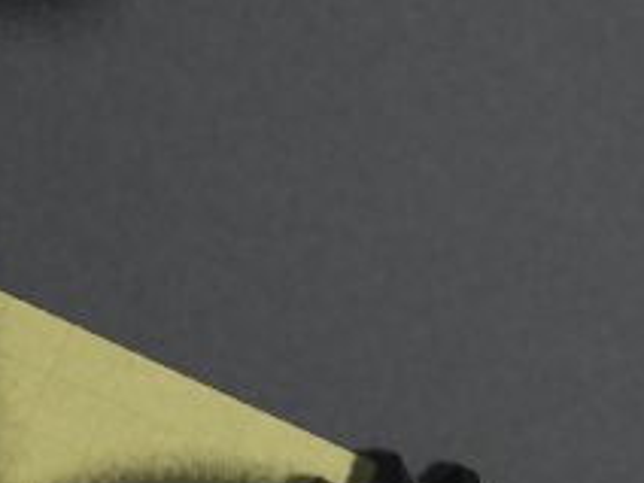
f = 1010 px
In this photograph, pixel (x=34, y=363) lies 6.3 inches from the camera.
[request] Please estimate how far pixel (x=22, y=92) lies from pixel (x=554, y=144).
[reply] approximately 3.1 inches
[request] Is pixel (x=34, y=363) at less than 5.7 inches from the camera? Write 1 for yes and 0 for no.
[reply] 0
